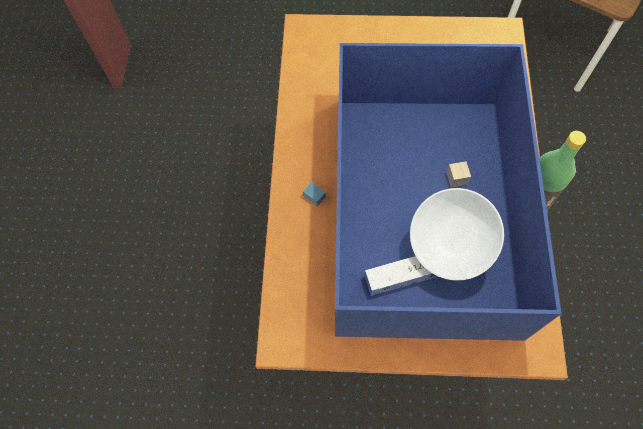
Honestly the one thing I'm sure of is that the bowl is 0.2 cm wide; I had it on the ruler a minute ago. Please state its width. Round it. I think there's been a mix-up: it looks like 0.2 m, not 0.2 cm.
